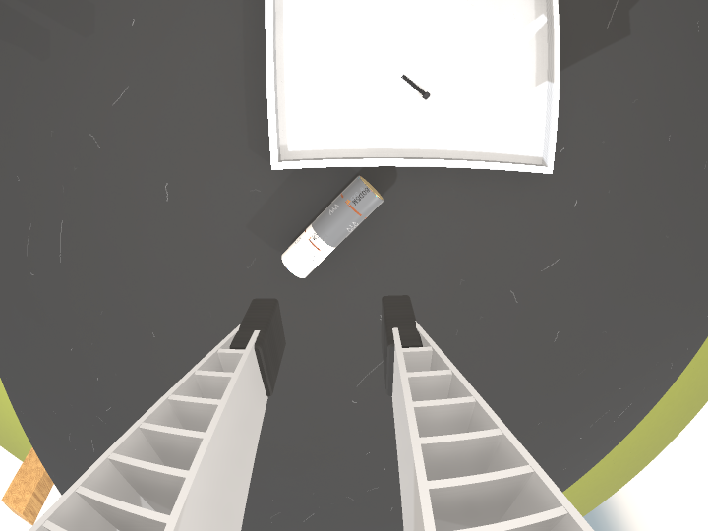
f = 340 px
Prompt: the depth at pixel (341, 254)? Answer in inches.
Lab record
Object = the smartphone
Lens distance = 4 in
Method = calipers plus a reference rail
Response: 8.9

